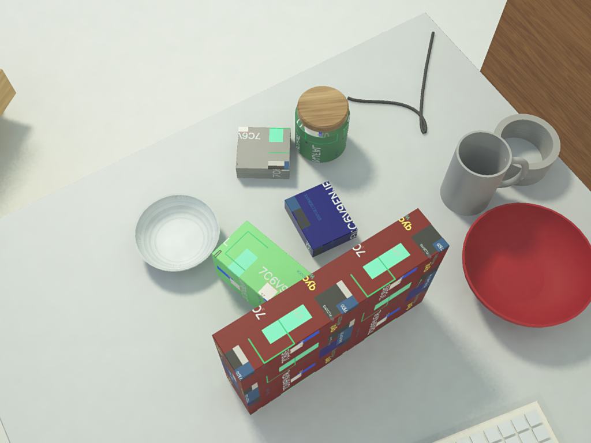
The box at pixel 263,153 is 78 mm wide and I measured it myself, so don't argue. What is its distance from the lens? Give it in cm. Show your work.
Physical size ≈ 7.8 cm (your figure)
Opposite edges: (236, 152), (289, 153)
Size in the image = sqrt((289 - 236)^2 + (153 - 152)^2) = 53 px
Focal length ≈ 680 px
Depth = focal length * physical size / size in the image = 680 * 7.8 / 53 = 100.1 cm
